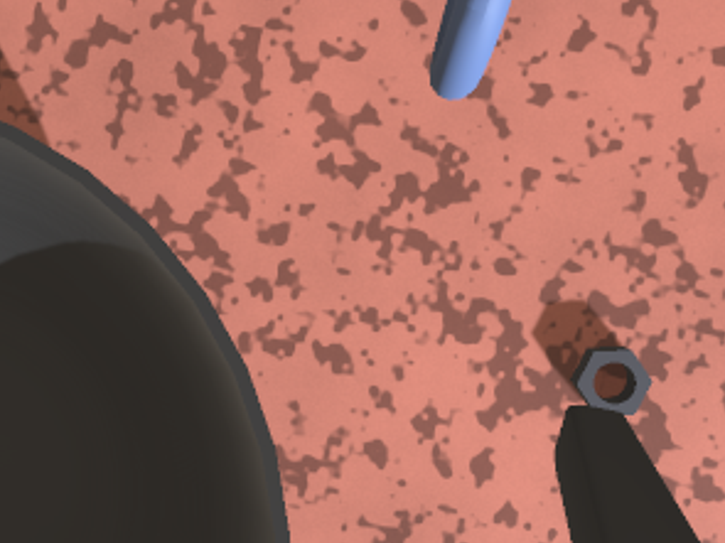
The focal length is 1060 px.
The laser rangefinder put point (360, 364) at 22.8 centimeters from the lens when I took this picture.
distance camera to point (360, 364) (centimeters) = 22.8
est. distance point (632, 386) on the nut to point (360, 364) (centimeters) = 5.6
